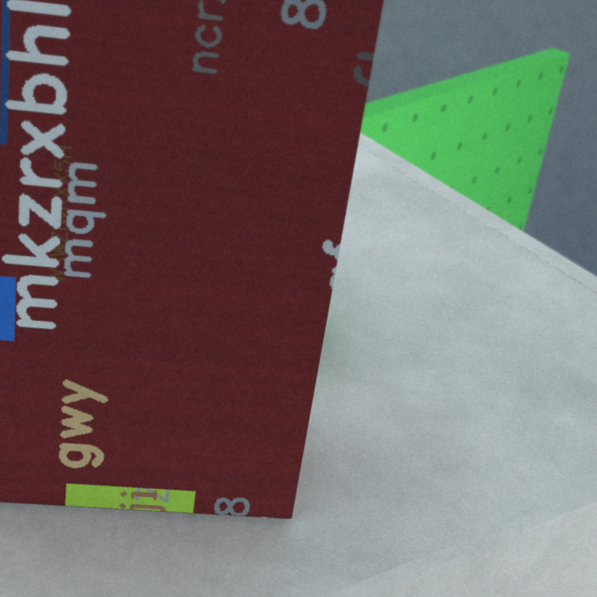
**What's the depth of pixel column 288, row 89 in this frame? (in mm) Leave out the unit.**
215

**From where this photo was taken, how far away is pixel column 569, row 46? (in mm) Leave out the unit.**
2810

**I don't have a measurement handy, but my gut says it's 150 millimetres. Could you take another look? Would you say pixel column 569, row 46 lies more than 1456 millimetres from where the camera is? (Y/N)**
Y

